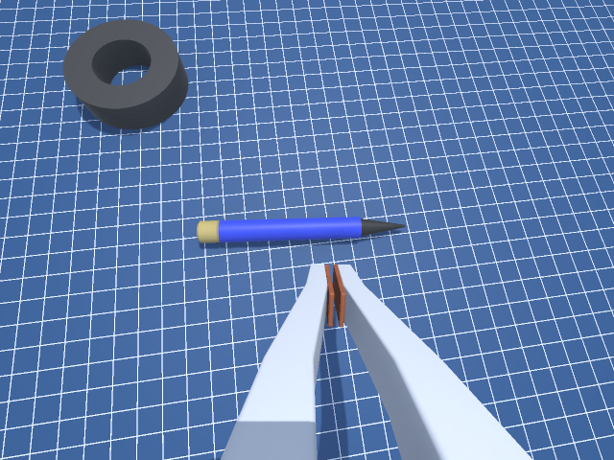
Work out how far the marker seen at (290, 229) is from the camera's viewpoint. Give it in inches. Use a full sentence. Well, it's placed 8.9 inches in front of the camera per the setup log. In camera coordinates, the marker seen at (290, 229) has a depth of 8.9 inches.
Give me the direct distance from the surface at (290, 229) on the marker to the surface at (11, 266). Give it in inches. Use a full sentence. The straight-line distance between the surface at (290, 229) on the marker and the surface at (11, 266) is 7.8 inches.
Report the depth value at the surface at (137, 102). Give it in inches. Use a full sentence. The camera sees the surface at (137, 102) at a depth of 9.3 inches.
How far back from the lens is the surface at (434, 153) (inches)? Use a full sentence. The range from the camera to the surface at (434, 153) is 10.6 inches.
